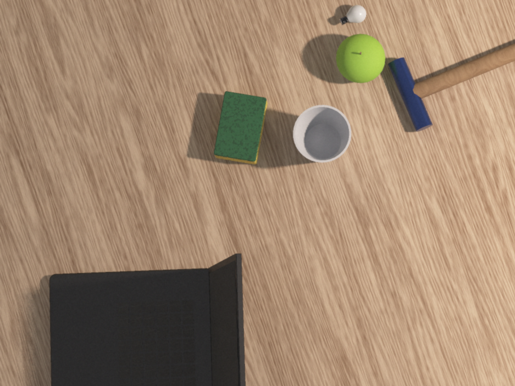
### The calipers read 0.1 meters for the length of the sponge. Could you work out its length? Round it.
It's 0.1 meters, as stated.

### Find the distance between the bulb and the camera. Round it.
2.8 meters.

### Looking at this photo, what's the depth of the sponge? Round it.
Depth: 2.7 meters.

